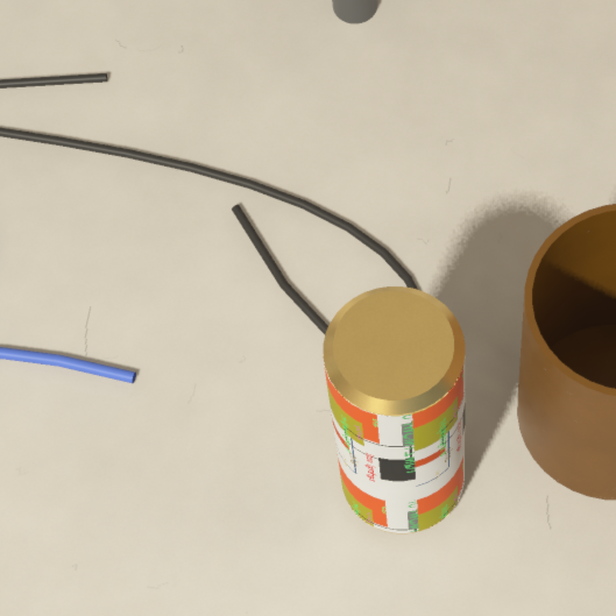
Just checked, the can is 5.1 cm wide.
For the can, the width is 5.1 cm.
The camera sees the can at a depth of 73.3 cm.
